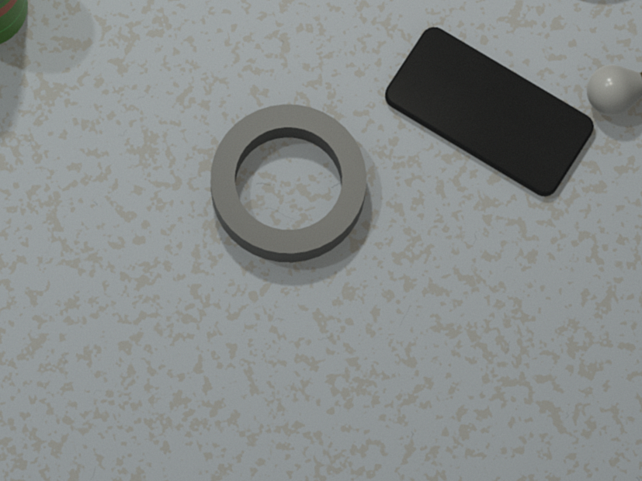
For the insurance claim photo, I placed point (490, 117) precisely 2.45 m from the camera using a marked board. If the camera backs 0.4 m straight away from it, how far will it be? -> 2.85 m
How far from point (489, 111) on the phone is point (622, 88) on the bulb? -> 0.11 m
